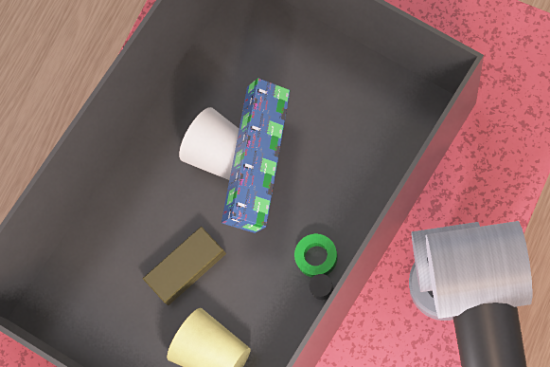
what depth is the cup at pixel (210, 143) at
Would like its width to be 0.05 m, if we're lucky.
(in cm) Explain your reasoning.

True size ≈ 6.7 cm
Opposite edges: (187, 130), (234, 149)
Apparent size = √((234 − 187)² + (149 − 130)²) = 51 px
Focal length ≈ 1060 px
Depth = focal length × true size / apparent size = 1060 × 6.7 / 51 = 139.3 cm
